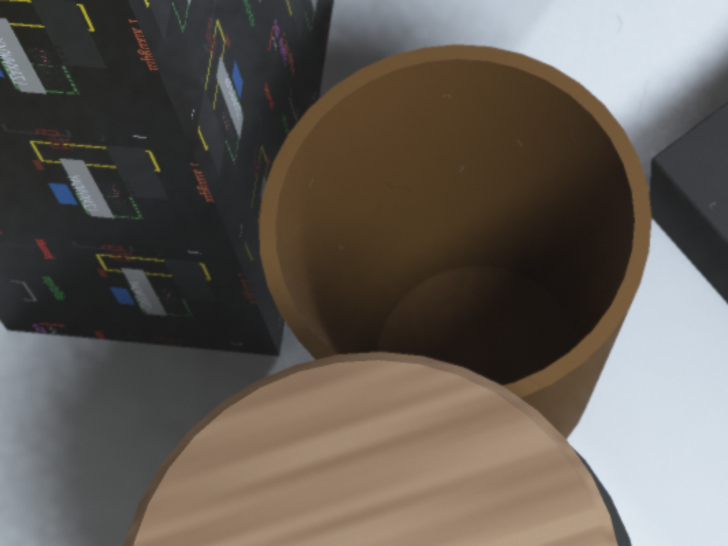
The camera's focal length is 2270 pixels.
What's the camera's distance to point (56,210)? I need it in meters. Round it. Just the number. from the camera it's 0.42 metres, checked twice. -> 0.42
